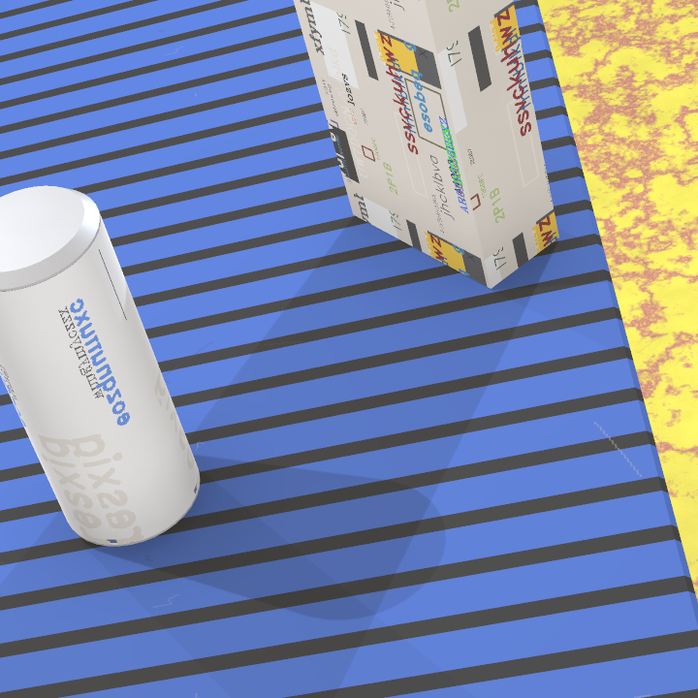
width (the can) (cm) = 5.2
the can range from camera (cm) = 63.9
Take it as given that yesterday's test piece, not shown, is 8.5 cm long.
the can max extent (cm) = 13.9
